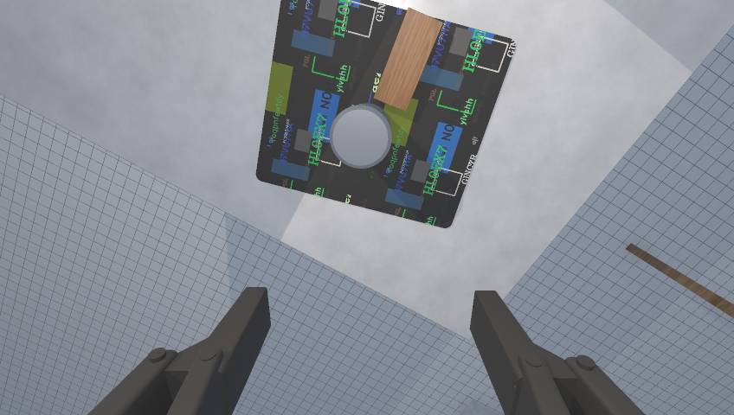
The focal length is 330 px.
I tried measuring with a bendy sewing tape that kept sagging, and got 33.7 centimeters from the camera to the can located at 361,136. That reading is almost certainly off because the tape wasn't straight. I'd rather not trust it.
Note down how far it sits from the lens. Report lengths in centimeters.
roughly 34.7 cm

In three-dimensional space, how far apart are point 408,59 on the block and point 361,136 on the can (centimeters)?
roughly 13.9 cm

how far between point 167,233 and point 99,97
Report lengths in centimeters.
roughly 127.5 cm

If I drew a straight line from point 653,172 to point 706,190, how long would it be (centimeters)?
roughly 23.9 cm

